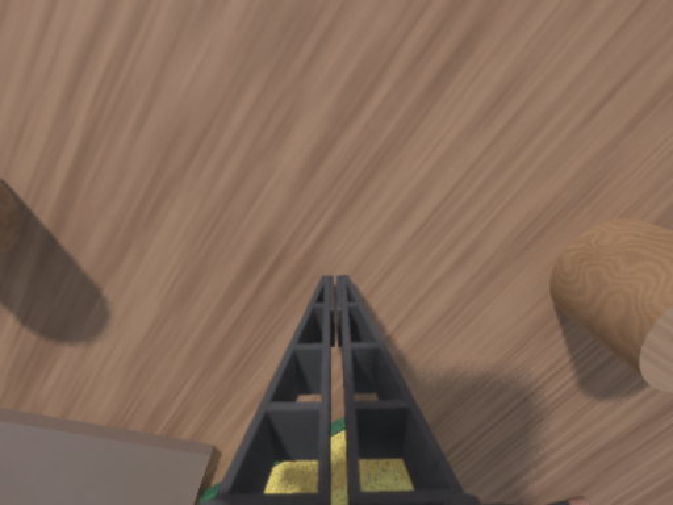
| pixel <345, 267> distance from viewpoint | 12.7 centimetres. |
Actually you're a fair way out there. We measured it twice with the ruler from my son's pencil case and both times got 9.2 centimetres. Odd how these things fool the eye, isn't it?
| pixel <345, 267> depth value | 9.2 centimetres. |
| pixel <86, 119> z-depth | 7.2 centimetres. |
